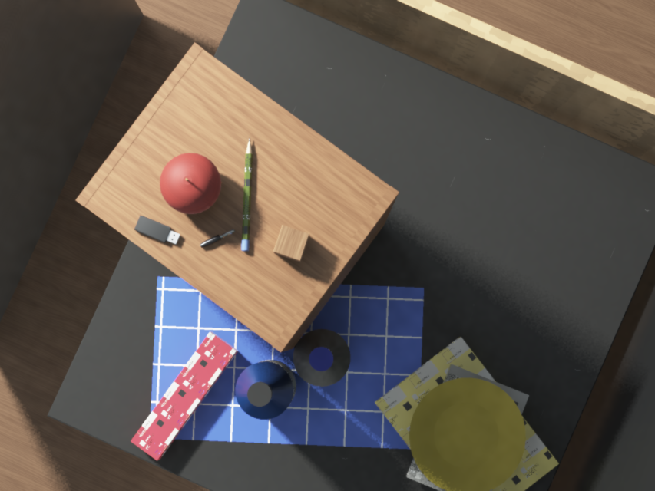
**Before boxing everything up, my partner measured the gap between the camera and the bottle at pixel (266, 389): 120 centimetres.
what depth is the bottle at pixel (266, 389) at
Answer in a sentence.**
Relative to the camera, the bottle at pixel (266, 389) sits at a depth of 120 centimetres.

